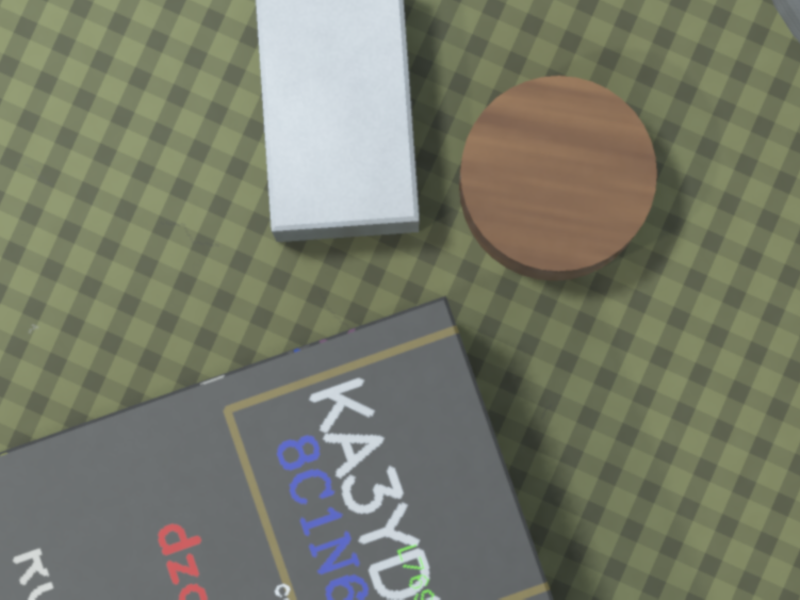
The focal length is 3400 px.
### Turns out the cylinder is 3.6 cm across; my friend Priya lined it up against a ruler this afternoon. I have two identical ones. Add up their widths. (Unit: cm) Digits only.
7.2

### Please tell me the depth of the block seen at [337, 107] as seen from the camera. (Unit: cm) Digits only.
59.7

